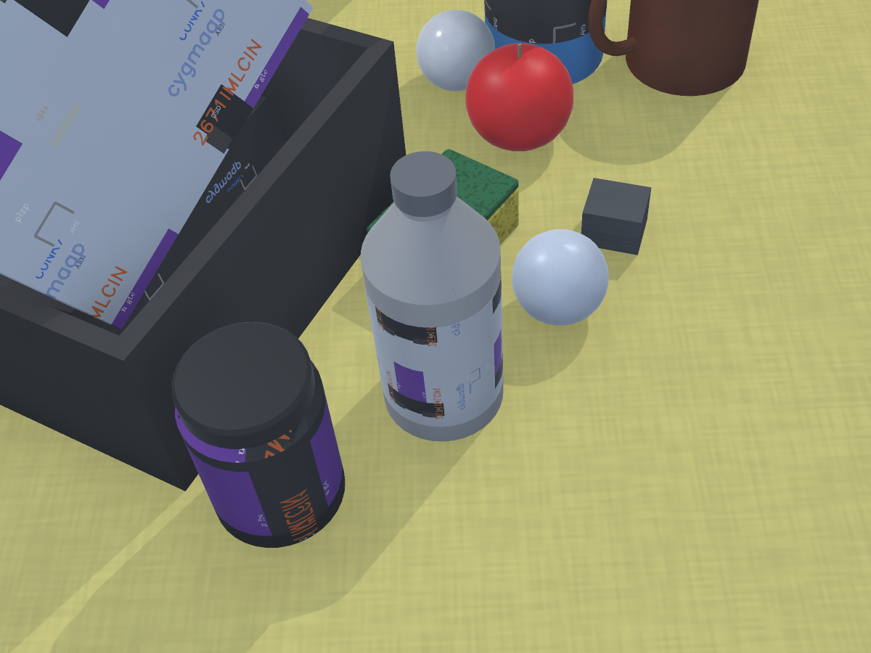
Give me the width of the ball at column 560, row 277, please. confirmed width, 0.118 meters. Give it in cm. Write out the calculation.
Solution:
Real size ≈ 11.8 cm (given)
There's nothing to calculate: the width is 11.8 cm.
